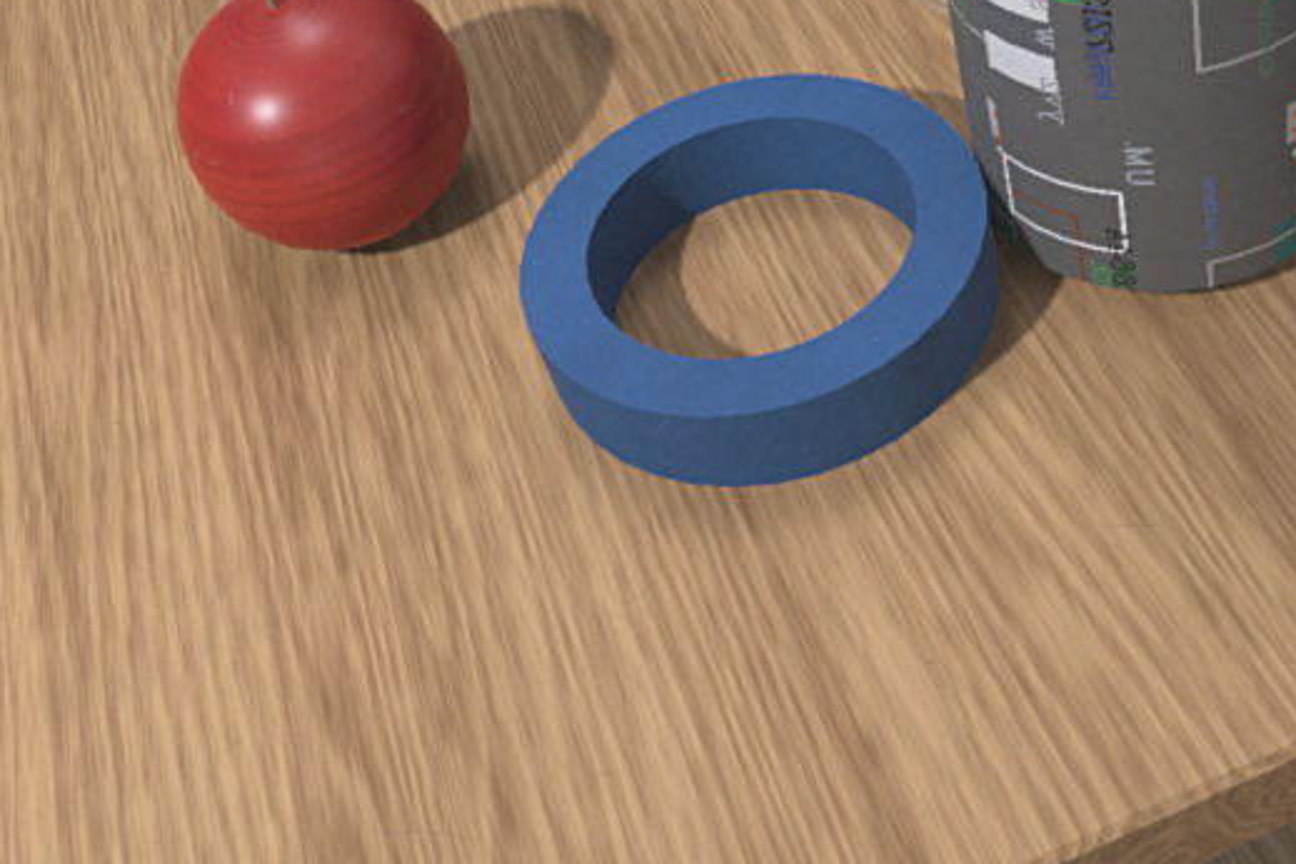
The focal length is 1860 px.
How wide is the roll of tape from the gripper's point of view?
approx. 10.3 centimeters
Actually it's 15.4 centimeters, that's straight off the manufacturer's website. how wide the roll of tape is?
15.4 centimeters
